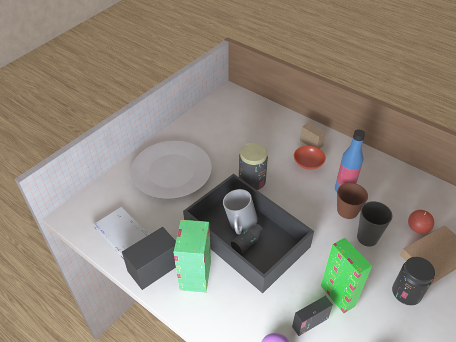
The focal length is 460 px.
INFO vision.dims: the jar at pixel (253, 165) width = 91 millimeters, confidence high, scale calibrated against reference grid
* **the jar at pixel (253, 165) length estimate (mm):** 141
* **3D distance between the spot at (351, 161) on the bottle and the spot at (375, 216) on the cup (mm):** 186
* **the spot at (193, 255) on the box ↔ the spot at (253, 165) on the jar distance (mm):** 428
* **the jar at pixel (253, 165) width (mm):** 91
